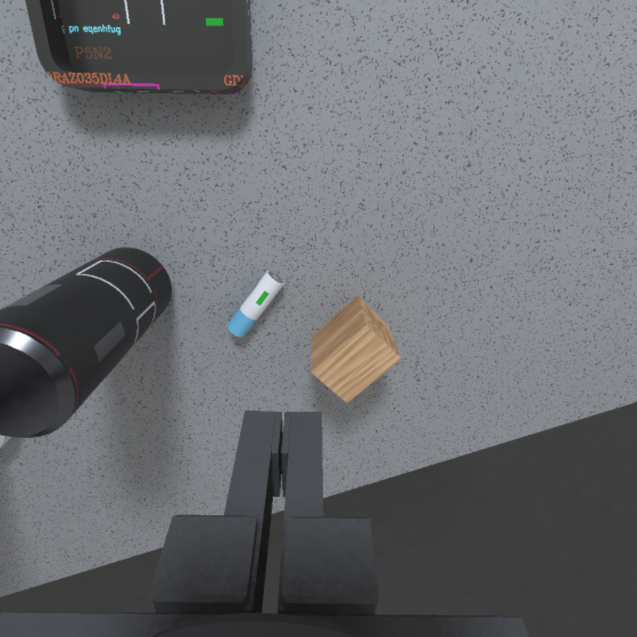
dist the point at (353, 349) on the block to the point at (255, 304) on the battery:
7.5 cm
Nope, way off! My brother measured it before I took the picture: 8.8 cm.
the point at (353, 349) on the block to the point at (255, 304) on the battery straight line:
8.8 cm
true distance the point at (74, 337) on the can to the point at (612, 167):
37.4 cm
